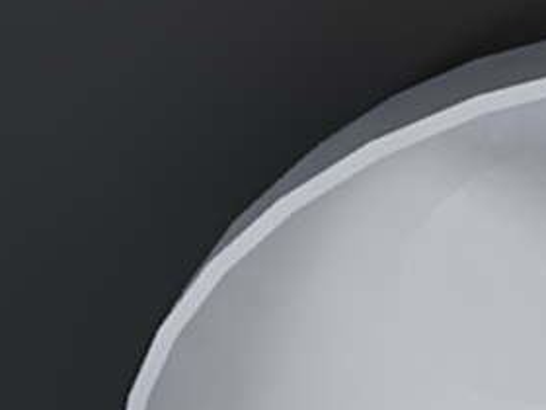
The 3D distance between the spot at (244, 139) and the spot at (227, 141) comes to 0.4 cm.
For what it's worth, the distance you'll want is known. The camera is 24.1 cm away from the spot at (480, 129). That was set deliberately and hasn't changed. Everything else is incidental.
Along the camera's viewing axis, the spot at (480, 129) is 24.1 cm out.
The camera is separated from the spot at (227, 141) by 25.4 cm.
